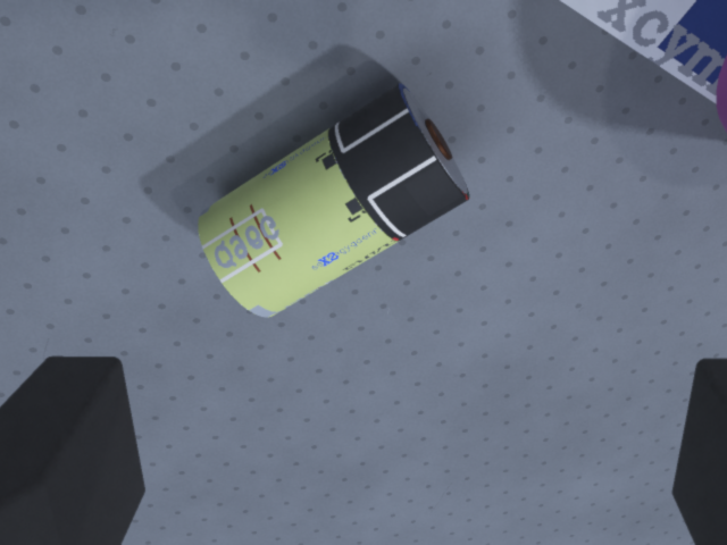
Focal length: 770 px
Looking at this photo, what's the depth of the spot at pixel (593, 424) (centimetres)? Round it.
30cm.
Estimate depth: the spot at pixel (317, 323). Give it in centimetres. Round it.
25cm.
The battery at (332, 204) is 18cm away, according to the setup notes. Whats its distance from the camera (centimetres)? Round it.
18cm.
